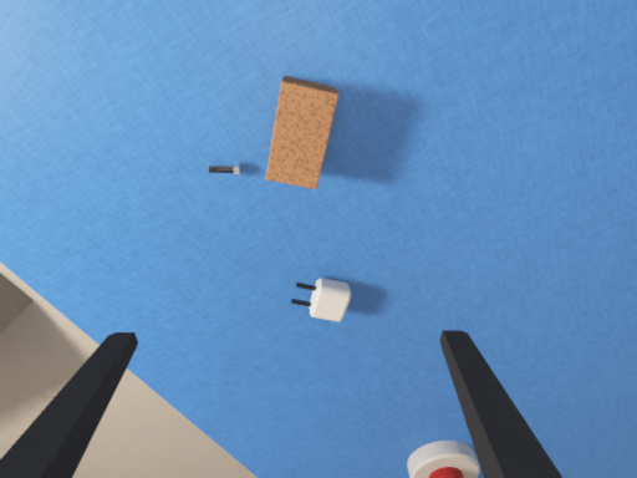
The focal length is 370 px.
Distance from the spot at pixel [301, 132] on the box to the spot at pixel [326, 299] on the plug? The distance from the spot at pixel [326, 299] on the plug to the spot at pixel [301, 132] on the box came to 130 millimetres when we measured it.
130 millimetres.
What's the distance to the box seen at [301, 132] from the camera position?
~212 millimetres.
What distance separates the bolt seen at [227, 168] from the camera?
~248 millimetres.
